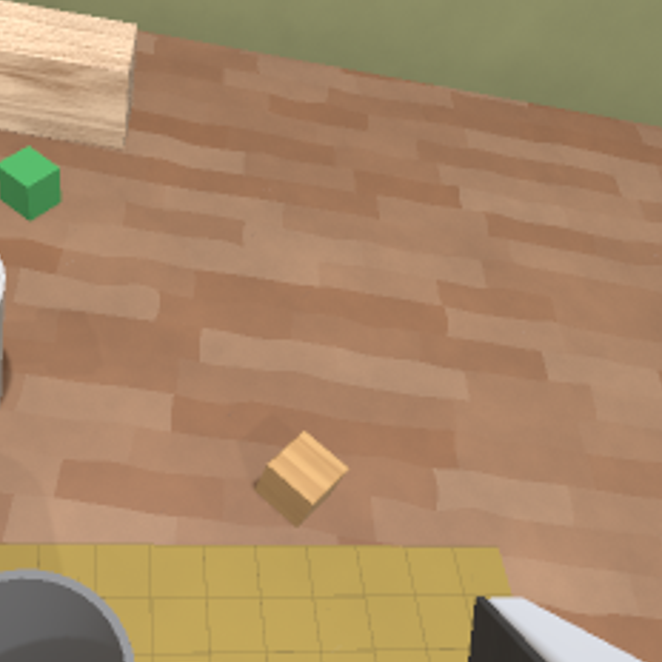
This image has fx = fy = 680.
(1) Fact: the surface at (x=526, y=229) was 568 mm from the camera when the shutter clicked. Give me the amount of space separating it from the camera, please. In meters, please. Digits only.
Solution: 0.568
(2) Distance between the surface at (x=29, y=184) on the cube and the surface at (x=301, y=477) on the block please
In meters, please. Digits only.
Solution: 0.248
